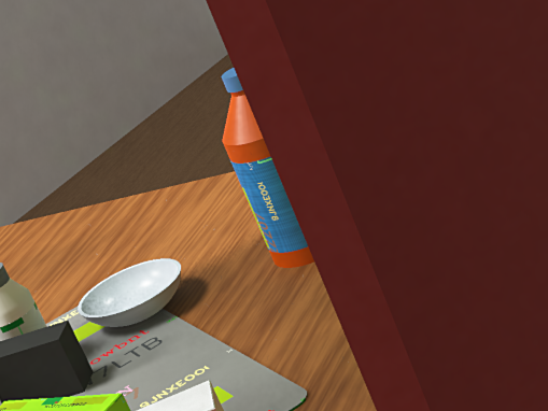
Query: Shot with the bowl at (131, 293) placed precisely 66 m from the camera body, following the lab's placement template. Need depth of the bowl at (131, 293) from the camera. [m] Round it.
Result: That 66 m doesn't fit this picture. I'd estimate 1.35 m.
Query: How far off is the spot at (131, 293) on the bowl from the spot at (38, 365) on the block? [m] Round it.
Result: 0.16 m
